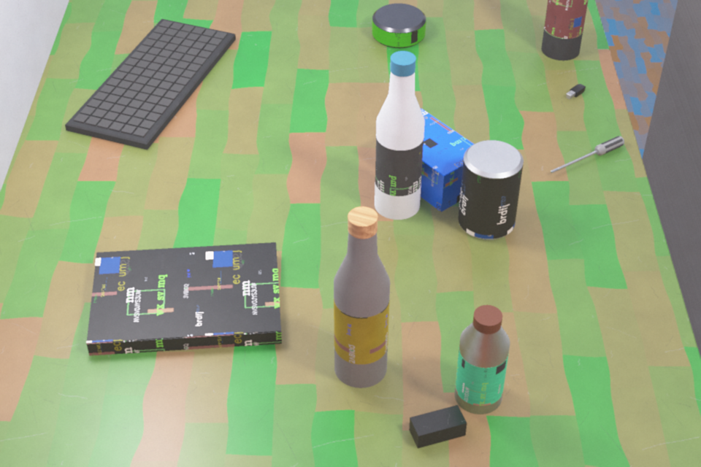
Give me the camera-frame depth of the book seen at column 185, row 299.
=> 1.348 m
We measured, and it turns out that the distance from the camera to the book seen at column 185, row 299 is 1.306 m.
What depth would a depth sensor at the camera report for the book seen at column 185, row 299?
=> 1.306 m
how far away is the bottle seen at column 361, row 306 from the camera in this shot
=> 1.15 m
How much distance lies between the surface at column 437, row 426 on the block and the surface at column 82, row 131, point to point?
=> 0.69 m
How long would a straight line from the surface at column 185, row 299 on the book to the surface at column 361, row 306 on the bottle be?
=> 0.255 m
